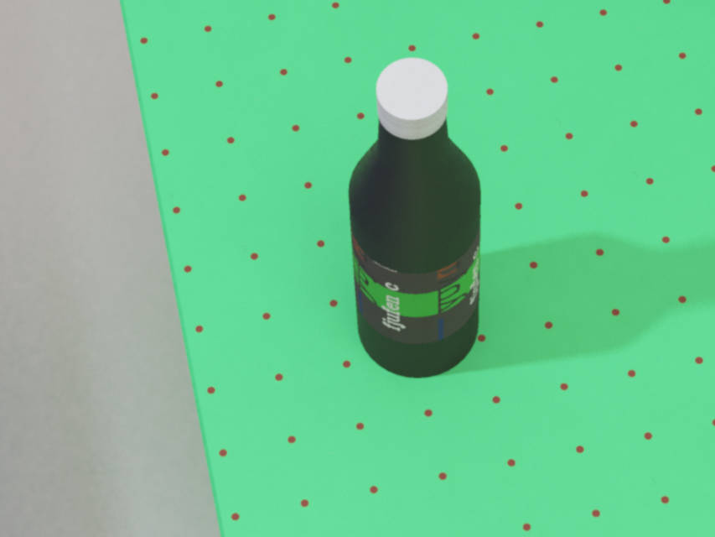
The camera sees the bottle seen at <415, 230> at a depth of 1.3 m.
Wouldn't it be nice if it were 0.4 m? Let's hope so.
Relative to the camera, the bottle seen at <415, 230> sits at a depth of 1.3 m.
